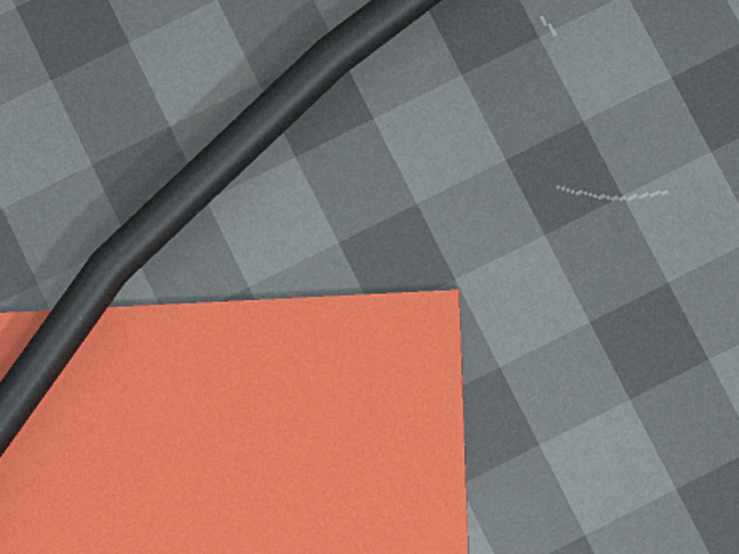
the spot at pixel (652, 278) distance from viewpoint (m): 0.25
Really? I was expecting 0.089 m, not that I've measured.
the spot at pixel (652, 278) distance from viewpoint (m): 0.25
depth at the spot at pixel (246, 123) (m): 0.254
